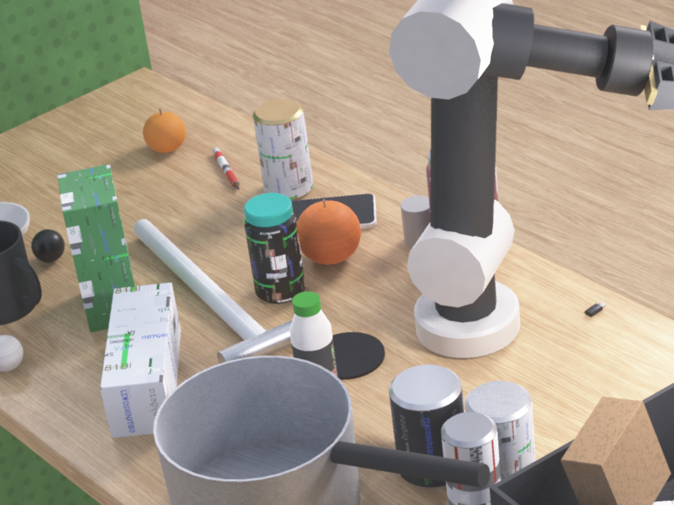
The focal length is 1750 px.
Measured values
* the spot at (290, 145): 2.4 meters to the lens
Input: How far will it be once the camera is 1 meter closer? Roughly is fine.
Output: That comes to 1.4 meters.
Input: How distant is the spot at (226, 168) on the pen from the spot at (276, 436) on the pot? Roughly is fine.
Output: The direct distance between the spot at (276, 436) on the pot and the spot at (226, 168) on the pen works out to 0.6 meters.
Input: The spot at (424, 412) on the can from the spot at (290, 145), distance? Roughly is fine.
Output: Straight-line distance, the spot at (424, 412) on the can to the spot at (290, 145): 0.7 meters.
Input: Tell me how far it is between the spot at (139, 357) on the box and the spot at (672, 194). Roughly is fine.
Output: The vector from the spot at (139, 357) on the box to the spot at (672, 194) has a length of 2.1 meters.
